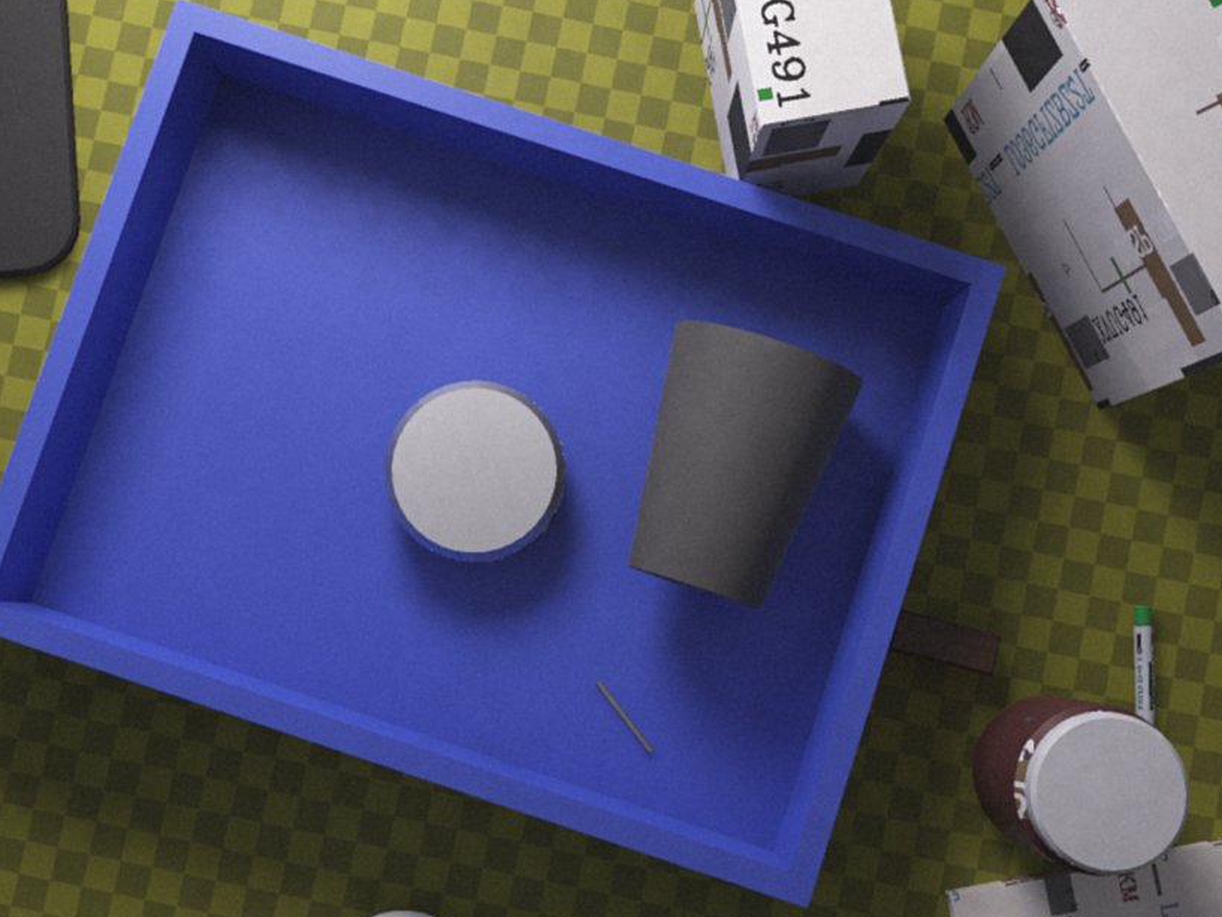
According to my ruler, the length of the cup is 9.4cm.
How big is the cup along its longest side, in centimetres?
9.4cm
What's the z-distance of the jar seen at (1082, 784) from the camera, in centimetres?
67.8cm
